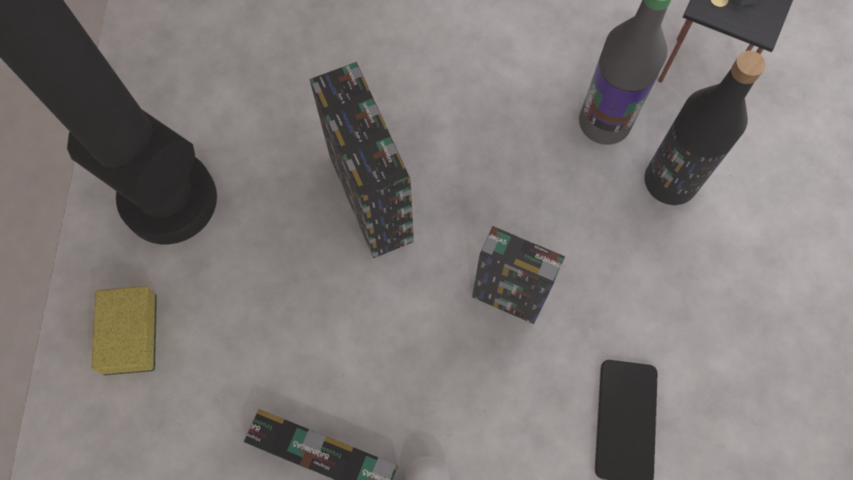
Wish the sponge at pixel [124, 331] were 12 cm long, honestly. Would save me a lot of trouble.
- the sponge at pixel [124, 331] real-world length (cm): 11
